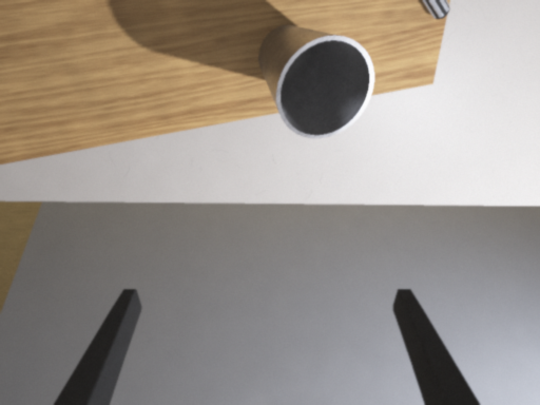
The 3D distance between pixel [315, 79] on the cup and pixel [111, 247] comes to 63.6 cm.
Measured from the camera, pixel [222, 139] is 39.1 cm away.
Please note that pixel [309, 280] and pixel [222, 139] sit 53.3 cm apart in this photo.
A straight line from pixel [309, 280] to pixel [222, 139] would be 53.3 cm long.
